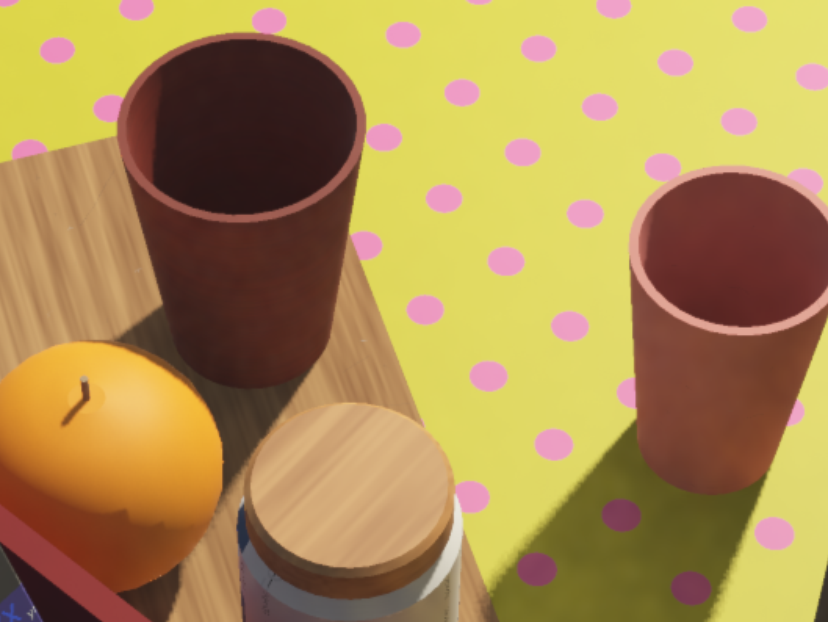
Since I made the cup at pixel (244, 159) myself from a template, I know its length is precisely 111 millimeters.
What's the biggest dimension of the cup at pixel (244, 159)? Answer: 111 millimeters
